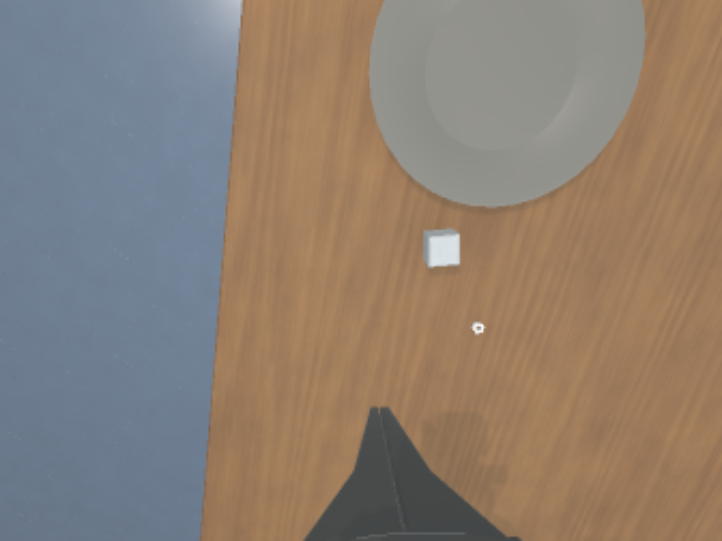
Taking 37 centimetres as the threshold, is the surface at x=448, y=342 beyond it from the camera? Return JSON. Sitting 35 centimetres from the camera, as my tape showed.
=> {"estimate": false}
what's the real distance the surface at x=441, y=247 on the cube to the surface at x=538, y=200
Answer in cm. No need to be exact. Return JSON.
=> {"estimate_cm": 8}
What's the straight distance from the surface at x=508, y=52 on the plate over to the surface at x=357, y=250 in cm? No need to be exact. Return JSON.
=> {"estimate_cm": 15}
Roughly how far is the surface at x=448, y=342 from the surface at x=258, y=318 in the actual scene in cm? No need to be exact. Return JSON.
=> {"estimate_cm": 15}
